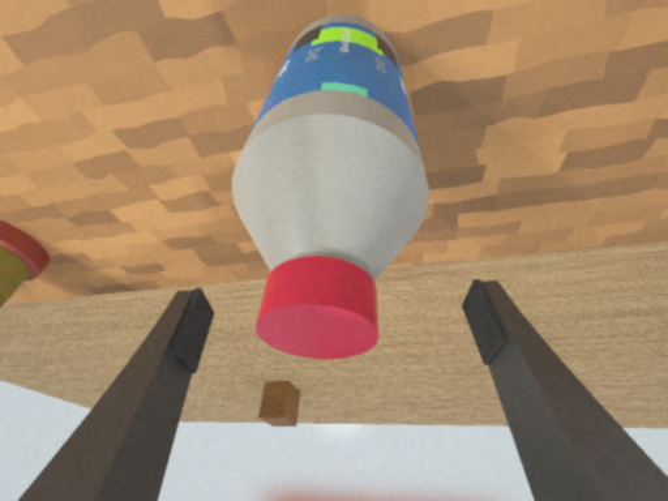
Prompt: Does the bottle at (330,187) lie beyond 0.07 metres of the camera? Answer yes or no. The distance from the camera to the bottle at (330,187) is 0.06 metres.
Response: no

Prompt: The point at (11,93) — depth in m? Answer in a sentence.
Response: The z-distance from the camera to the point at (11,93) is 0.15 metres.

